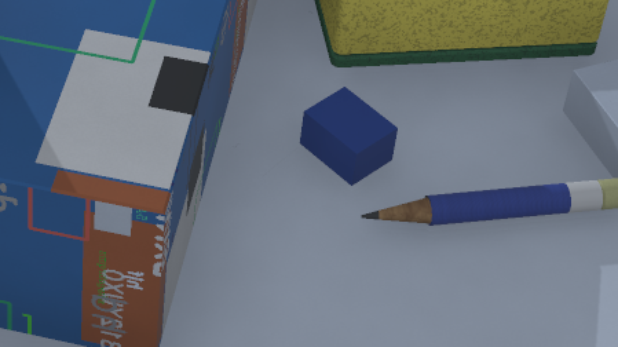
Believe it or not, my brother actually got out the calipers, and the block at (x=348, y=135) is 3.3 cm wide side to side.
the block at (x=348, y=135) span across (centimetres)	3.3
